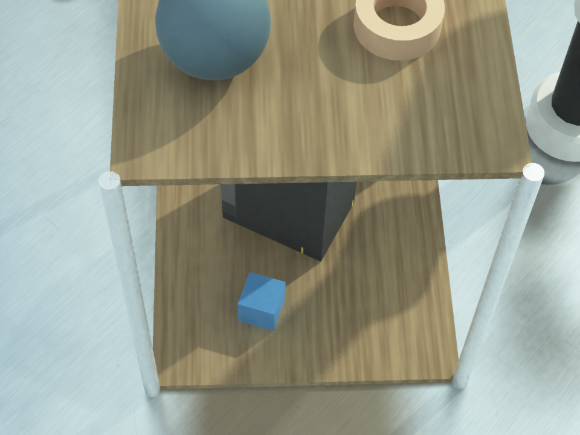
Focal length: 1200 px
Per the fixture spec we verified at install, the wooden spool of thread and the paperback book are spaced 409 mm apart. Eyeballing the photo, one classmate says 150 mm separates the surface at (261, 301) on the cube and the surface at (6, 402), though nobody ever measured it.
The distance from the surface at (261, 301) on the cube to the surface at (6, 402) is 212 mm.
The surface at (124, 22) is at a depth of 738 mm.
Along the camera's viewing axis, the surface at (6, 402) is 932 mm out.
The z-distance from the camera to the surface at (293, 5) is 748 mm.
